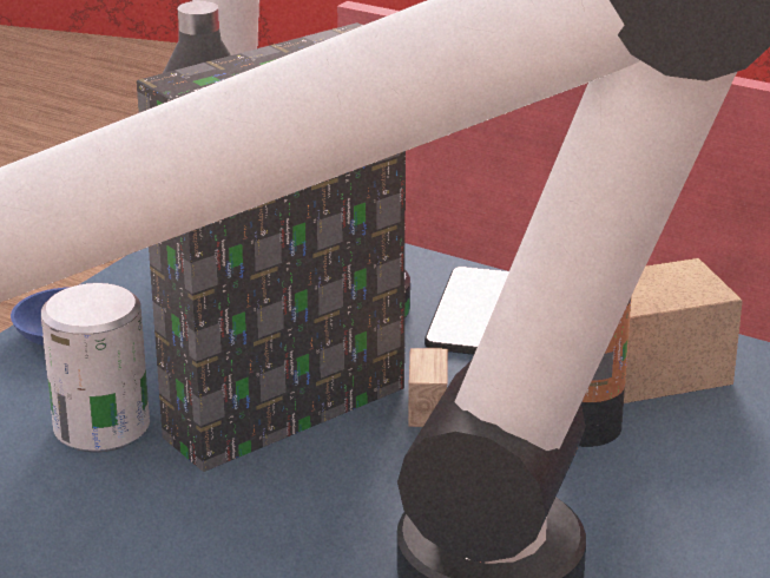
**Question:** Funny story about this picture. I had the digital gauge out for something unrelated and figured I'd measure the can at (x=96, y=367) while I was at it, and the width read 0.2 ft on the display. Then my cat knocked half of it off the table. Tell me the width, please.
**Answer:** 0.2 ft

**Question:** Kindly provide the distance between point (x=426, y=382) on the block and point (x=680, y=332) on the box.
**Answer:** roughly 0.6 ft

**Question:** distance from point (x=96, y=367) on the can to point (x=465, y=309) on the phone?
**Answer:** roughly 1 ft

